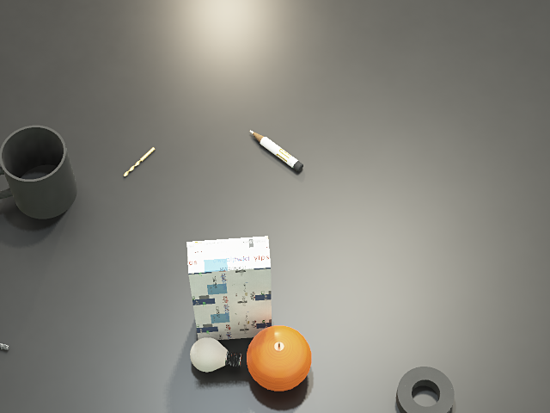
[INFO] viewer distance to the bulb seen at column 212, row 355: 1.32 m
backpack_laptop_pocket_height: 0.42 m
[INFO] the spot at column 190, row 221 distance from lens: 1.45 m
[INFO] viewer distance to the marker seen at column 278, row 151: 1.49 m
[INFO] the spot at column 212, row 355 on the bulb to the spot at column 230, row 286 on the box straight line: 0.11 m
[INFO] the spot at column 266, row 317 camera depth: 1.33 m
